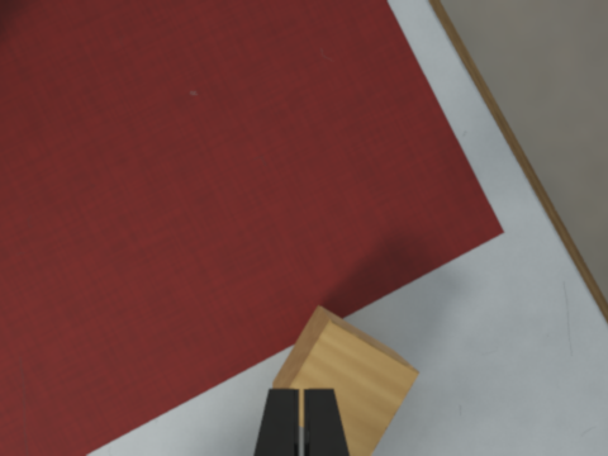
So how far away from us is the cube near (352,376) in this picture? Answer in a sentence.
It's 18 cm away.
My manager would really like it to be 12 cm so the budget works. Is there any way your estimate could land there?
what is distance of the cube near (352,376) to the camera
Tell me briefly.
Close to 18 cm.
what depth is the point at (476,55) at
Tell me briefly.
Estimated at 84 cm.
